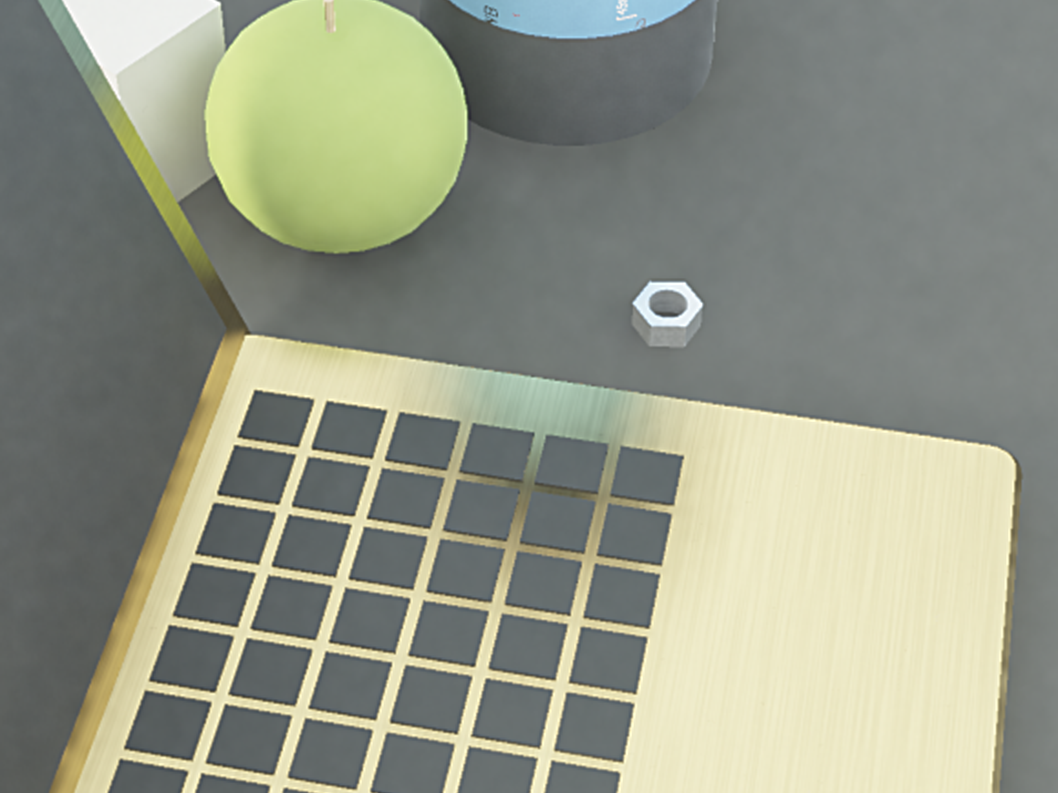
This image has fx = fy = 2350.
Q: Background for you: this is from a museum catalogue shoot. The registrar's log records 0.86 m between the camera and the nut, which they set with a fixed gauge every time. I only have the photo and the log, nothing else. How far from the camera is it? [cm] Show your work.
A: Distance: about 86.0 cm (given)
There's nothing to calculate: the depth is 86.0 cm.
